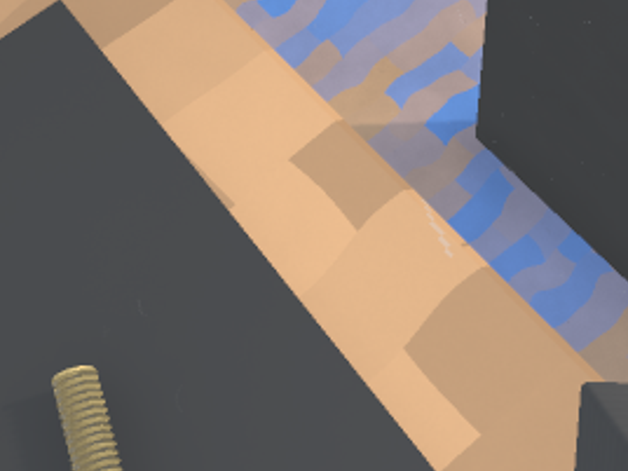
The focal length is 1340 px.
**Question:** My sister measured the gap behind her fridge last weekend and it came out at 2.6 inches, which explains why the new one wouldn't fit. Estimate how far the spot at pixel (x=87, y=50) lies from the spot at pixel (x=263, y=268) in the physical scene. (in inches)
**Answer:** 2

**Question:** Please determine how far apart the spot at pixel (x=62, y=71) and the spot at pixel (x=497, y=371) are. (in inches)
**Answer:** 4

